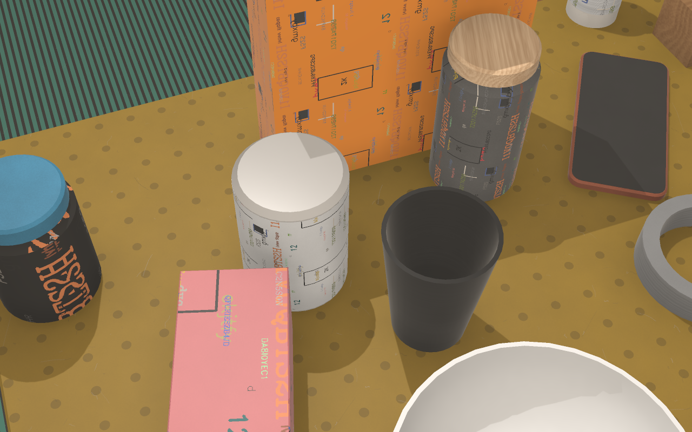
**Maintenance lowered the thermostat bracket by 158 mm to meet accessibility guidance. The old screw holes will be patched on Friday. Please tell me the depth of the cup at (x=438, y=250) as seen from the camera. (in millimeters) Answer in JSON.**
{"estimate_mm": 598}

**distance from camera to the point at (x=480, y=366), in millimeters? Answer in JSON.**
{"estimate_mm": 538}

